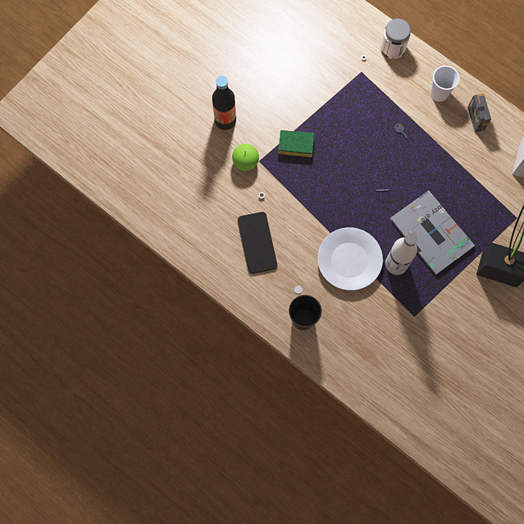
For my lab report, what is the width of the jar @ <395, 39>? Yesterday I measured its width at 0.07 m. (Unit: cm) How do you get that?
Actual size: about 7.0 cm (given)
Answer: 7.0 cm
